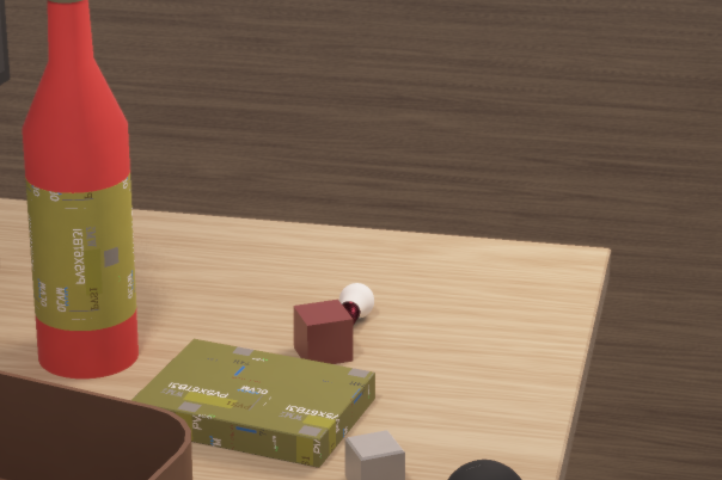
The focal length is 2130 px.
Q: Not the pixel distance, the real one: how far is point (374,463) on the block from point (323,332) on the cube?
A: around 0.19m
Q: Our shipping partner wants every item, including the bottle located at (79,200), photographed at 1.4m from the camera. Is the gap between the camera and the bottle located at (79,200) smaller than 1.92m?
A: yes
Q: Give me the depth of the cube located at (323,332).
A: around 1.58m
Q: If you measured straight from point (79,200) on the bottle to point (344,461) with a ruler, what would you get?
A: around 0.27m
